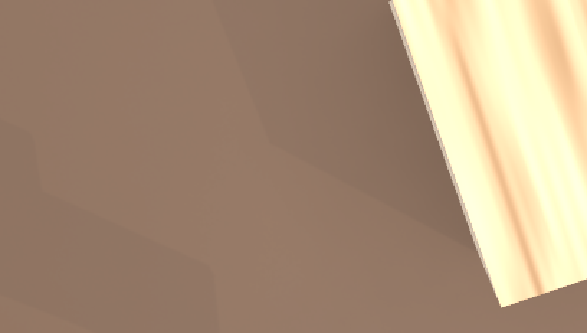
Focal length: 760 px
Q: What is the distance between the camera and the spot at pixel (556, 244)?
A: Somewhere near 12.4 cm.
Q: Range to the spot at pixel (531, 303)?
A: About 15.8 cm from the camera.
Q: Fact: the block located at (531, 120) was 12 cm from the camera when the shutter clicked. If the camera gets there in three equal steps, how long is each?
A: It works out to 4 cm.
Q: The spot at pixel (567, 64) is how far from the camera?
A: Depth: 11.8 cm.
